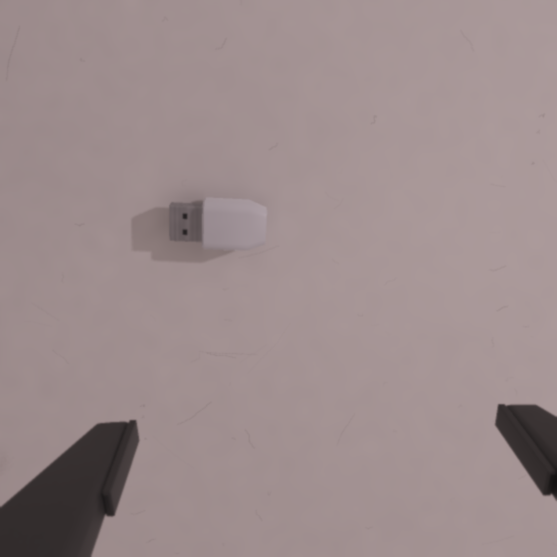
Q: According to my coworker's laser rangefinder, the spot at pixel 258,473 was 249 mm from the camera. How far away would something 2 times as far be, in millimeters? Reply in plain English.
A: It works out to 498 mm.
